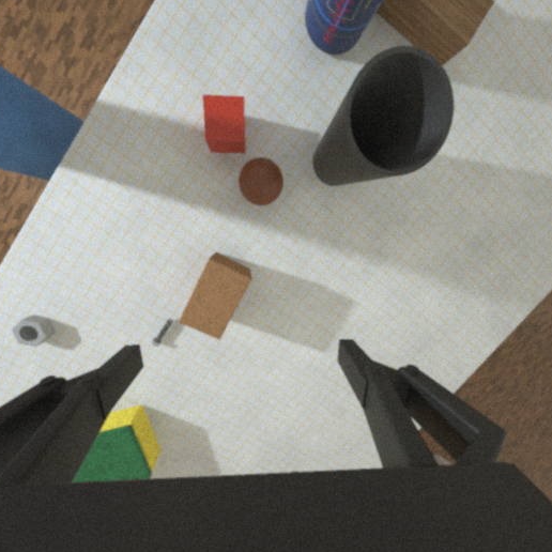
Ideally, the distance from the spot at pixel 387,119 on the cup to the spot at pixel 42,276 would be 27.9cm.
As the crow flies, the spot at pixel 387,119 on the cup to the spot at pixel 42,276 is 33.4cm.
